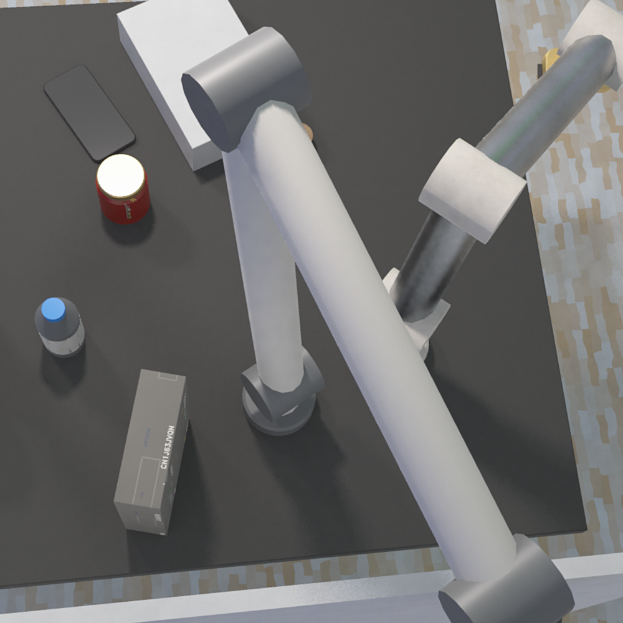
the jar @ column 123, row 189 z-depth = 168 centimeters
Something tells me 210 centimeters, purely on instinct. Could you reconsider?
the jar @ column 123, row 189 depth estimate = 168 centimeters
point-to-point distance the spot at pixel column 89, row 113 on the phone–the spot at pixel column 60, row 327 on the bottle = 38 centimeters
